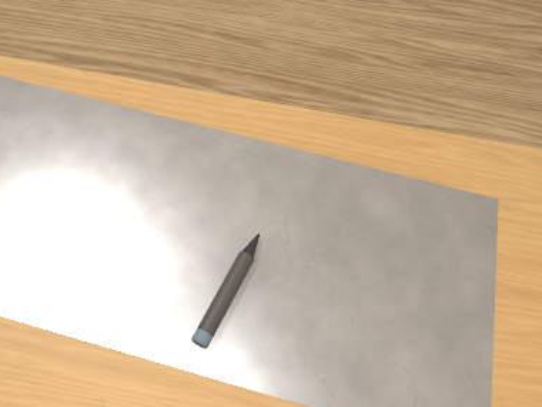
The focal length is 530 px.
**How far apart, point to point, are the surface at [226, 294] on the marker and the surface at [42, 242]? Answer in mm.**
157 millimeters

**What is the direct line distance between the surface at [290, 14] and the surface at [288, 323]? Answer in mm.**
1220 millimeters

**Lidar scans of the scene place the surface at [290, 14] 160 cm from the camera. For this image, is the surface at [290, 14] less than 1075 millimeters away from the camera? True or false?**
False

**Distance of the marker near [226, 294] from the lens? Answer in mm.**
437 millimeters

